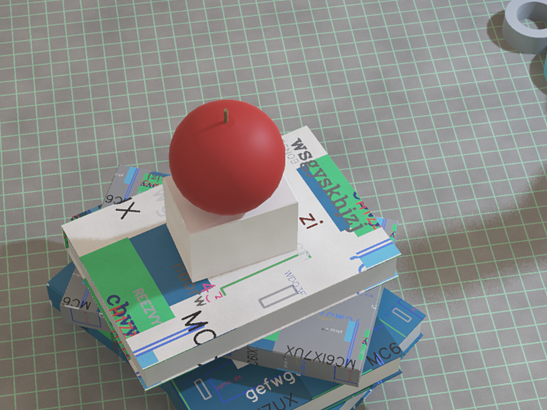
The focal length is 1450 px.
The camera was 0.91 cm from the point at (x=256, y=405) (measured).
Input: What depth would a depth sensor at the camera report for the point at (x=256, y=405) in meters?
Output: 0.91 cm can't be right. It looks like about 0.908 m.
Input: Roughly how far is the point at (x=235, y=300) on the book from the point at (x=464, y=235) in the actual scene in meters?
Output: 0.224 m
